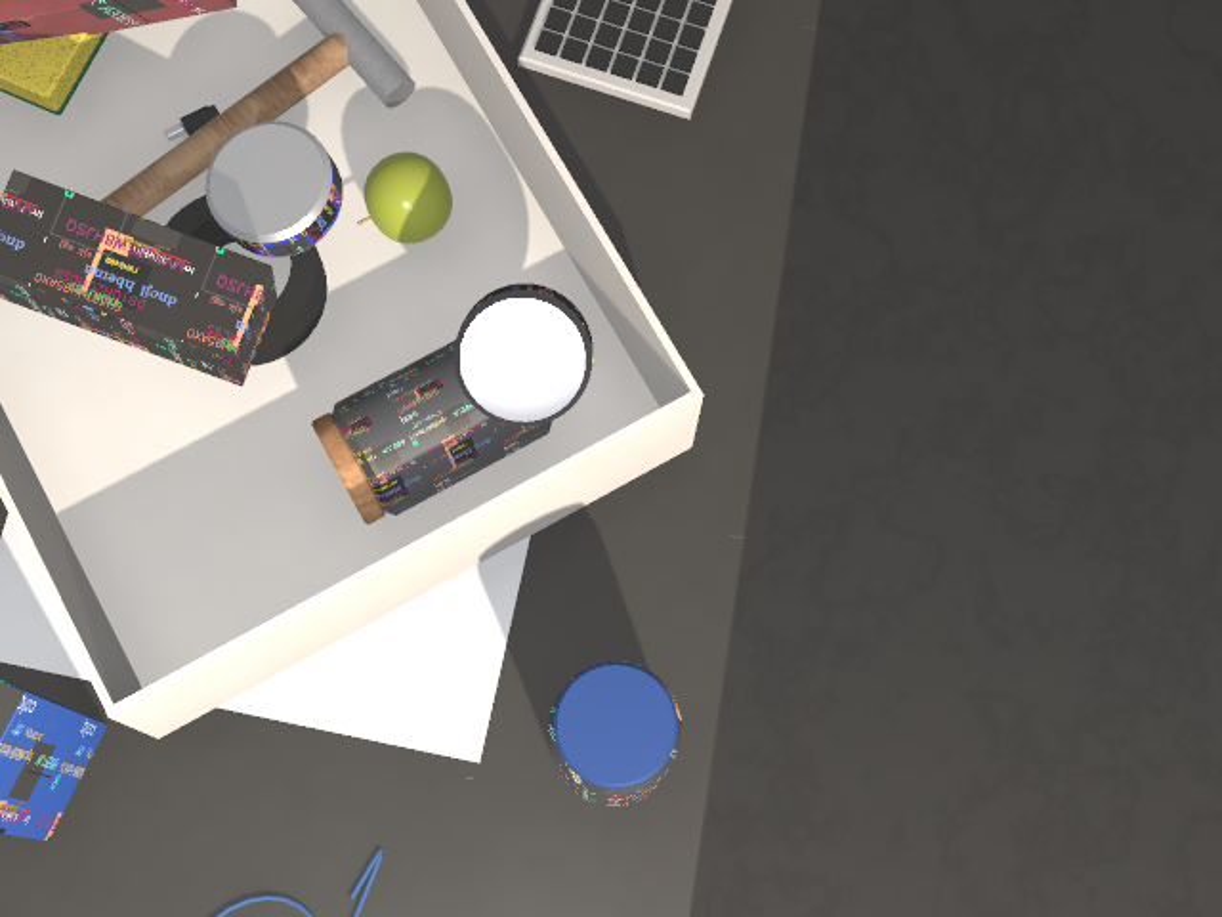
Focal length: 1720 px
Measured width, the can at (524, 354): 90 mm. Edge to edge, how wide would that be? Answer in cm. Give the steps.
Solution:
Real size = 9.0 cm (given)
No estimate is needed, so the answer is 9.0 cm.
